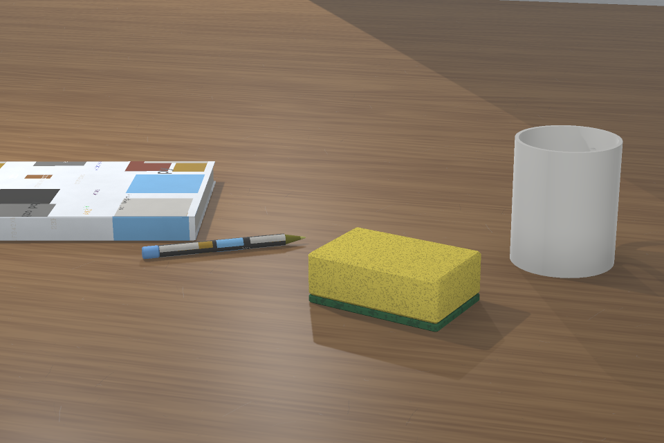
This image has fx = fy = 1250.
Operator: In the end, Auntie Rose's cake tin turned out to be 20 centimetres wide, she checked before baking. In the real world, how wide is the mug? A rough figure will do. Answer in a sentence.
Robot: In reality, the mug is 8 centimetres wide.
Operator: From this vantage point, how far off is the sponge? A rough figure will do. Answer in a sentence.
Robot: The camera sees the sponge at a depth of 90 centimetres.
